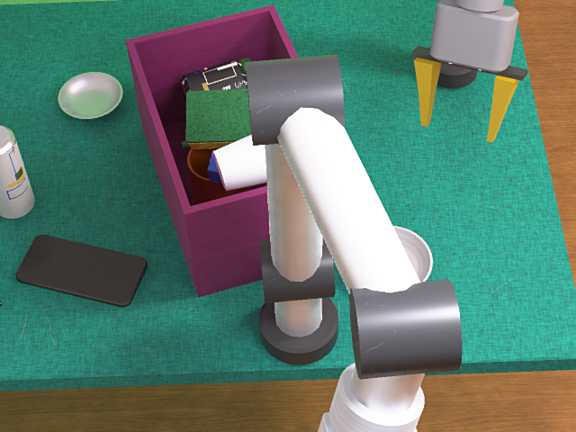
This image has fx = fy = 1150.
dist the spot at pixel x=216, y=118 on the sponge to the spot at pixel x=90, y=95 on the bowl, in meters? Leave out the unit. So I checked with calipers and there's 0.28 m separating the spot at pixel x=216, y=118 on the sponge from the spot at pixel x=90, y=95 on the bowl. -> 0.28
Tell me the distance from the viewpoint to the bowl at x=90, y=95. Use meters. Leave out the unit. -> 1.59
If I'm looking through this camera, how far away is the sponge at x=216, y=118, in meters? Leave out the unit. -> 1.38
